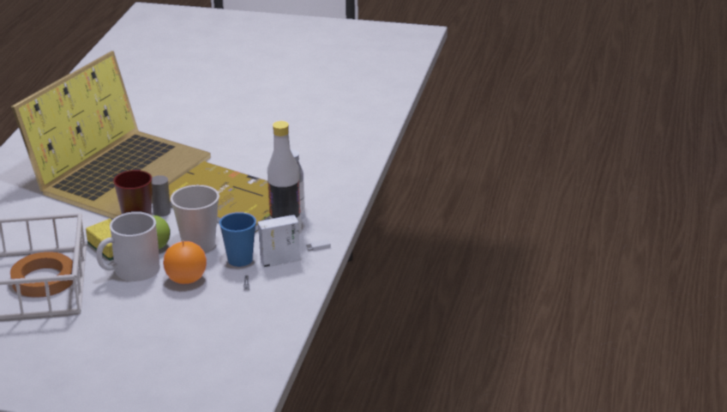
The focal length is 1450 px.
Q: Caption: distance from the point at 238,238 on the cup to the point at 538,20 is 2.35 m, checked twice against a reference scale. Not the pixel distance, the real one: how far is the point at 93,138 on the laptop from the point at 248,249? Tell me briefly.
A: Straight line: 0.41 m.
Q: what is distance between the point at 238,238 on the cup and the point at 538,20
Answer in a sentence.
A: The stated value is 2.35 m.
